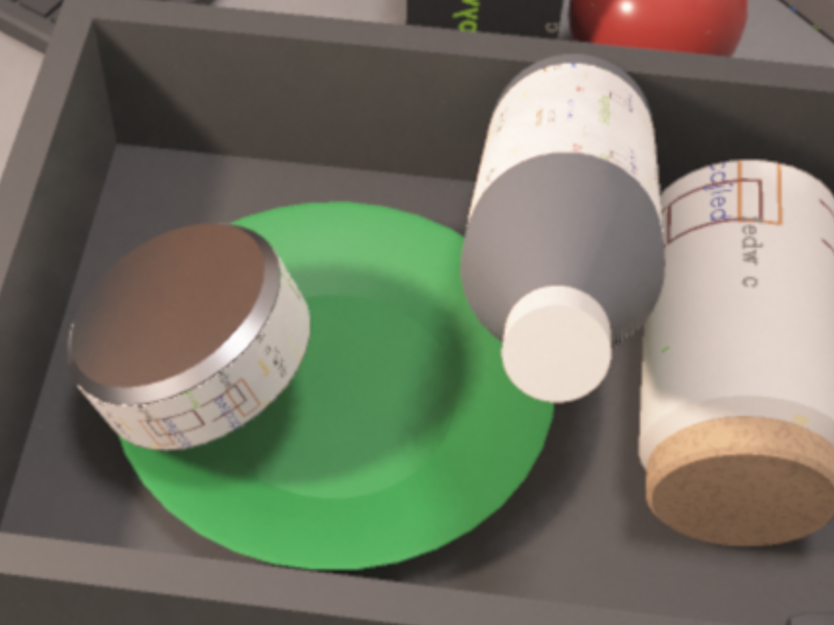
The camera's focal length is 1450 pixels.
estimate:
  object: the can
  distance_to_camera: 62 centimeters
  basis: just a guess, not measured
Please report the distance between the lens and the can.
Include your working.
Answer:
Real size ≈ 8.1 cm
Opposite edges: (98, 405), (283, 266)
Apparent size = √((283 − 98)² + (405 − 266)²) = 231 px
Distance = focal length × real size ÷ apparent size = 1450 × 8.1 ÷ 231 = 50.8 cm
